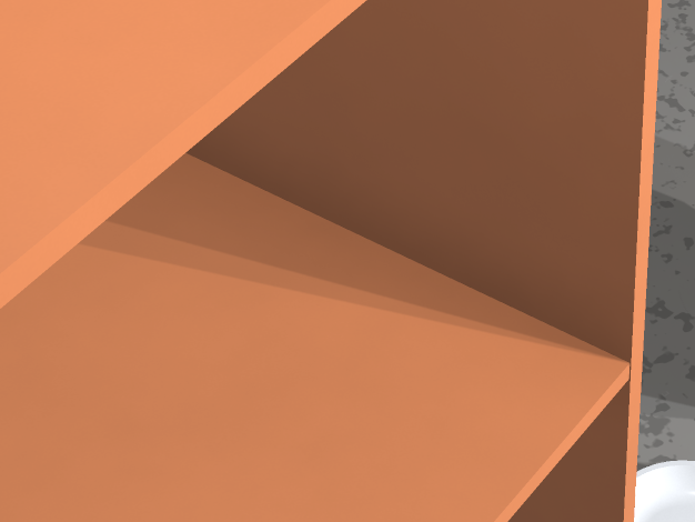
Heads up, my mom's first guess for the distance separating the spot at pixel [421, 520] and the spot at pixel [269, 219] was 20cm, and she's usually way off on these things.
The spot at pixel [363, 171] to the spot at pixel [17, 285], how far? approx 34.2cm
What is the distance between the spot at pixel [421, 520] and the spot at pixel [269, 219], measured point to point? ~15.7cm
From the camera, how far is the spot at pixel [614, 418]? Around 73.9cm.
